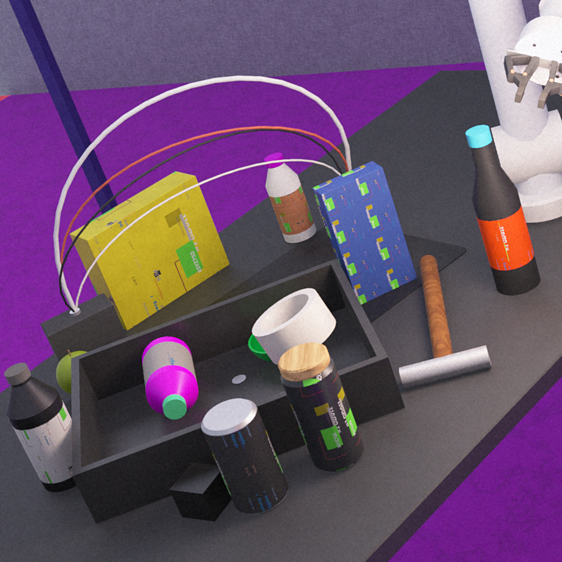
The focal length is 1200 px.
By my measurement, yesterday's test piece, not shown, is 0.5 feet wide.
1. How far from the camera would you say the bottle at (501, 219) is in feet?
5.1 feet
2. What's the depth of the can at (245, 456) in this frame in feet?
4.4 feet
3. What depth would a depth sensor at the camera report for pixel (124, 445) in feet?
5.2 feet
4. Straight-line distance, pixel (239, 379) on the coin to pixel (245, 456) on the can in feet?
1 foot
